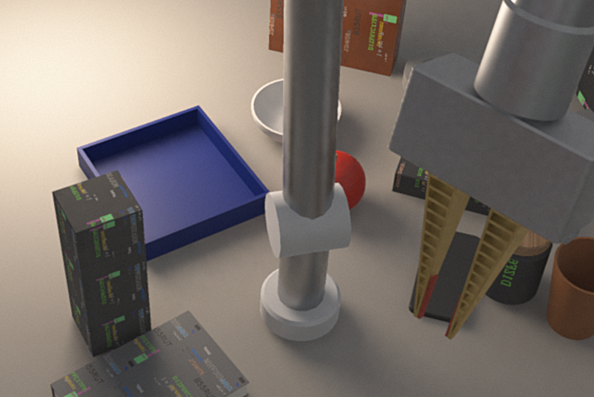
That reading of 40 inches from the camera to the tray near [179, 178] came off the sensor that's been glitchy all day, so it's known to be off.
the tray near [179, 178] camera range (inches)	54.6
